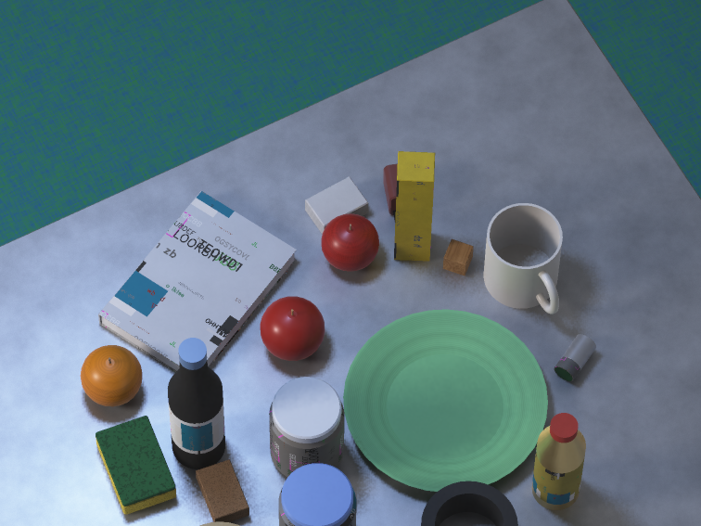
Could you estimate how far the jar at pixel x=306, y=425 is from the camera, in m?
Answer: Around 3.95m.
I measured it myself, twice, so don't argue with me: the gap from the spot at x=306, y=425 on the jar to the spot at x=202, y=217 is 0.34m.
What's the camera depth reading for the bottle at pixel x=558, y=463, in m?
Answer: Around 3.9m.
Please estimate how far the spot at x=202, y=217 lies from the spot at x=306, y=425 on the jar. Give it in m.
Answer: 0.34m.
